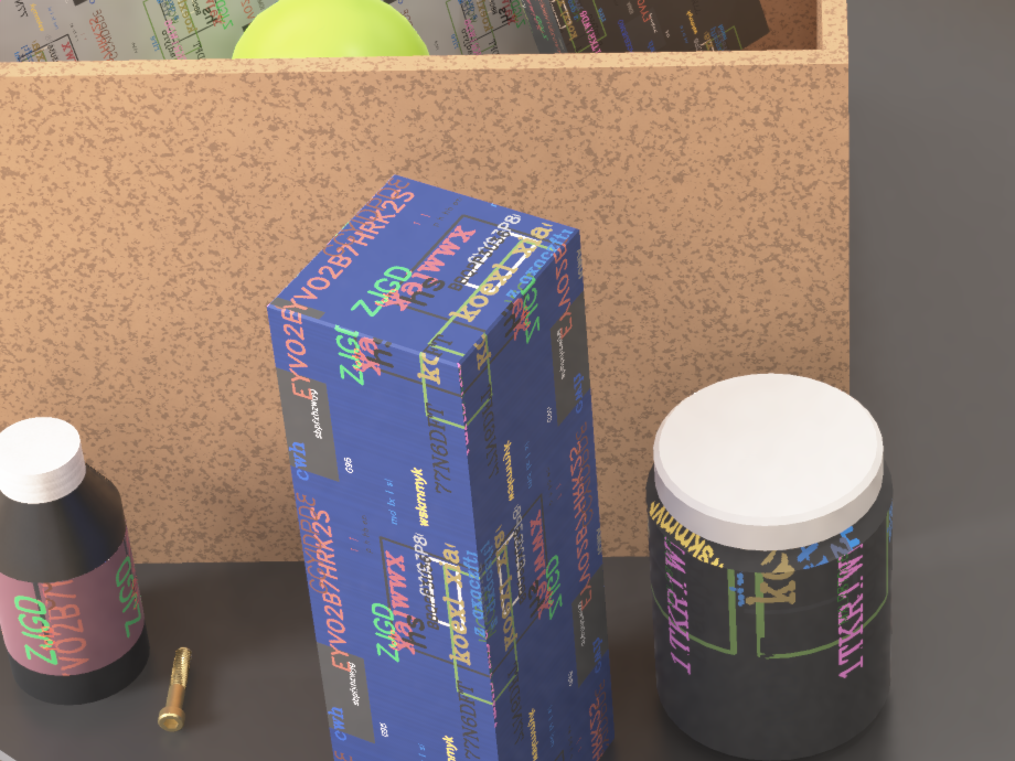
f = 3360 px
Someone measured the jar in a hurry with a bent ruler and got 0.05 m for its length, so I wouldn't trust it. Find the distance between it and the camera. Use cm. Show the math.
Real size ≈ 13.3 cm
Edge pixels: (768, 374), (768, 760)
Size in pixels = 760 − 374 = 386 px
Distance = focal length × real size / size in pixels = 3360 × 13.3 / 386 = 115.8 cm
